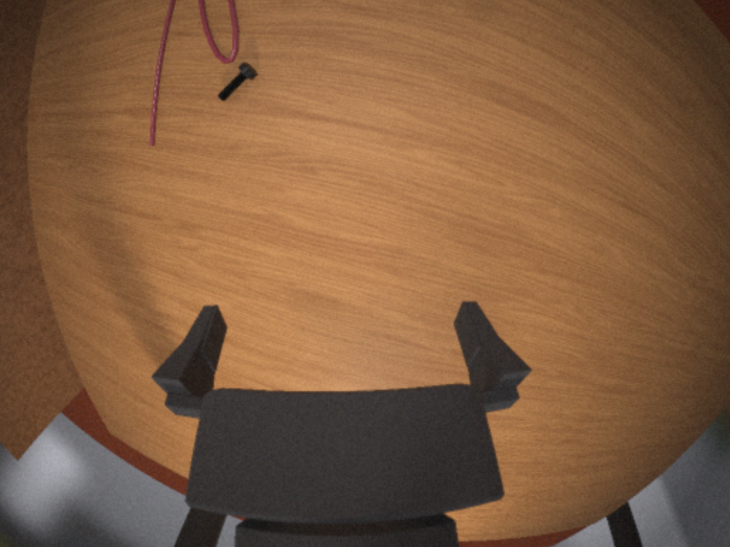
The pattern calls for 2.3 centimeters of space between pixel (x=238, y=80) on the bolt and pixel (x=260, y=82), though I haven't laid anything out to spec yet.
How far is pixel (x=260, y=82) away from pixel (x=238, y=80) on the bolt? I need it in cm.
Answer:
around 1.6 centimeters
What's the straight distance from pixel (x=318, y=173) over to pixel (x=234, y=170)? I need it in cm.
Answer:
around 6.8 centimeters
